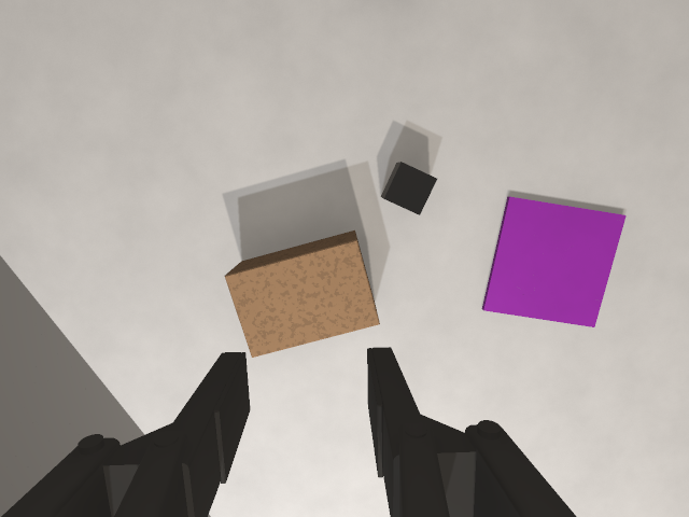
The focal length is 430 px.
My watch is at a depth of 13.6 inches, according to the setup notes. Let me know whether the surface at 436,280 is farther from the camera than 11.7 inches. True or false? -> true
